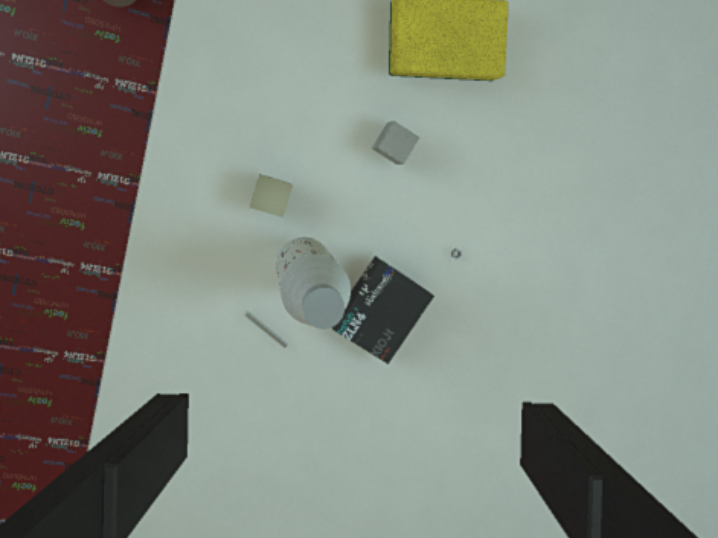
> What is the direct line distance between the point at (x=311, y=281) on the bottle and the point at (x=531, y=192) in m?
roughly 0.299 m
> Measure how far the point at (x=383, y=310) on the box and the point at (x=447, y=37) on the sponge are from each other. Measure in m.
roughly 0.274 m
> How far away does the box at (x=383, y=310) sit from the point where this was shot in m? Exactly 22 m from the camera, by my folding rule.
About 0.557 m, going by the photo. Is 22 m a typo?
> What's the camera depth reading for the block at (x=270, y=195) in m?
roughly 0.511 m
